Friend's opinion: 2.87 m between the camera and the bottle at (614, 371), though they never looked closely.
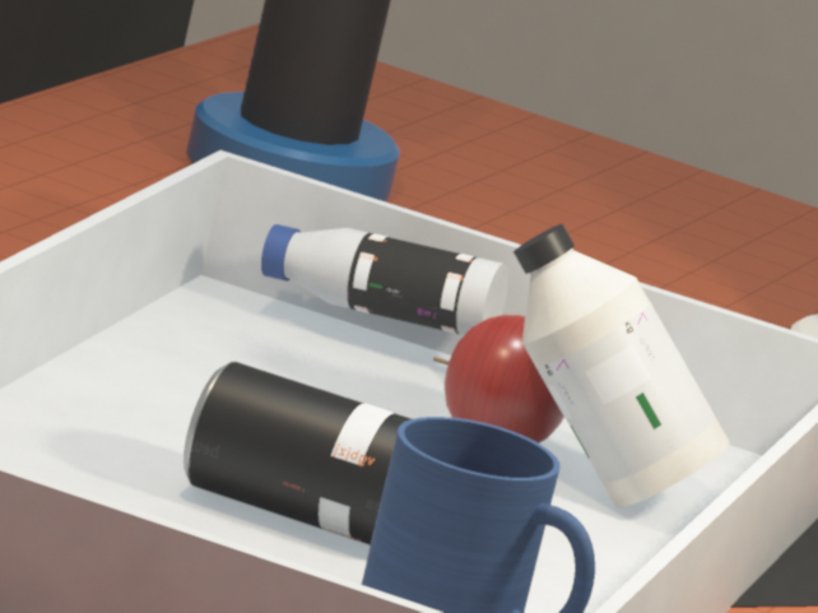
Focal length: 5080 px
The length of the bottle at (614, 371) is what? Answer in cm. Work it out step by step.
Depth ≈ 264.6 cm
Edge pixels: (537, 236), (677, 482)
Apparent span = √((677 - 537)² + (482 - 236)²) = 283 px
True span = depth · apparent span / focal length = 264.6 · 283 / 5080 = 14.7 cm
